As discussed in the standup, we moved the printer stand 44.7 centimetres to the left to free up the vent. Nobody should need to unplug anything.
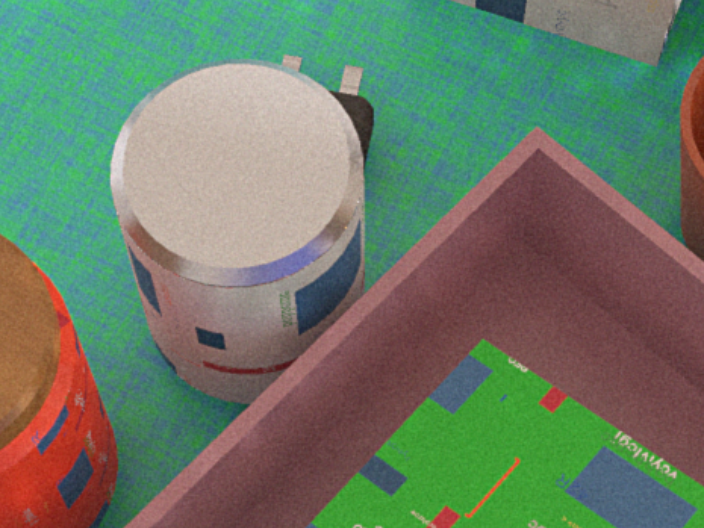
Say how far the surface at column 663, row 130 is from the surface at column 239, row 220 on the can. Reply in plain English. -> ~19.8 centimetres
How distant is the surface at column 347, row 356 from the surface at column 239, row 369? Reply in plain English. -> About 4 centimetres, straight-line.
